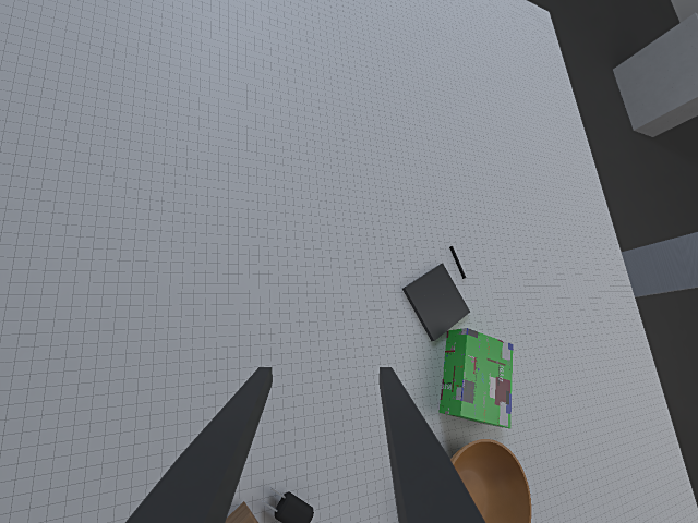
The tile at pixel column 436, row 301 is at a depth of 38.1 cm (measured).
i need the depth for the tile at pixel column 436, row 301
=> 38.1 cm
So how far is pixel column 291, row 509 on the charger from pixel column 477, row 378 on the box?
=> 20.1 cm
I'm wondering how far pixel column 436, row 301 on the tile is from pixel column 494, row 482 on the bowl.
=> 18.7 cm
